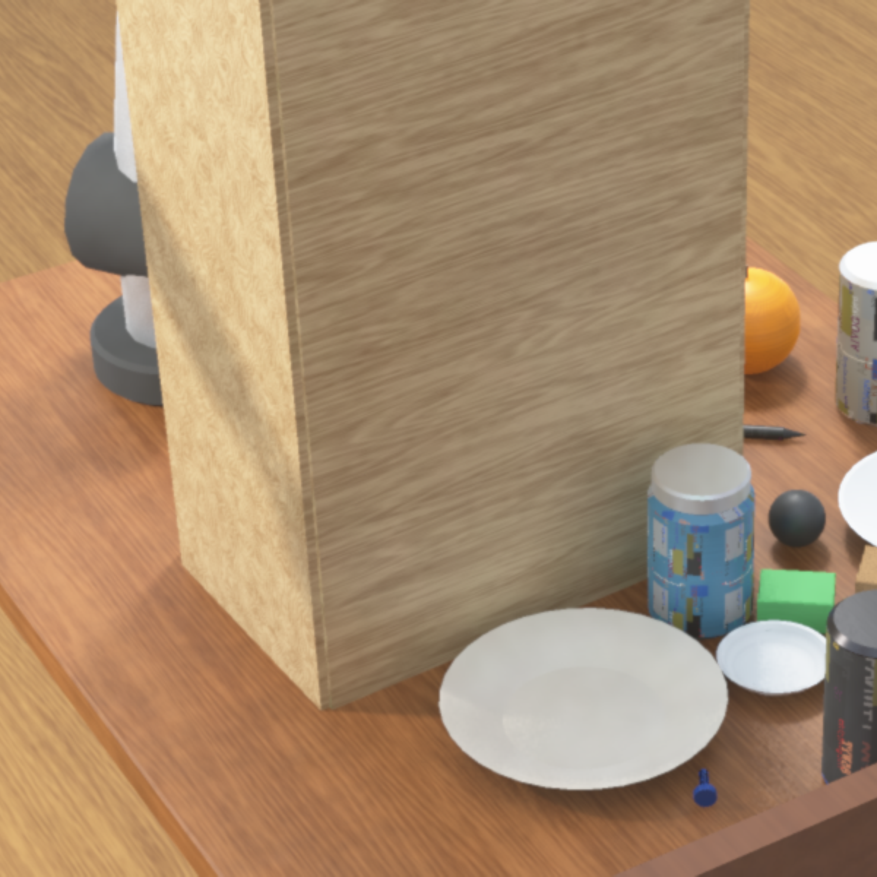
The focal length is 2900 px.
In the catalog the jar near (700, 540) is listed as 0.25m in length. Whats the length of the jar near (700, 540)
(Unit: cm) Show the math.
Real size ≈ 25.0 cm (your figure)
There's nothing to calculate: the length is 25.0 cm.
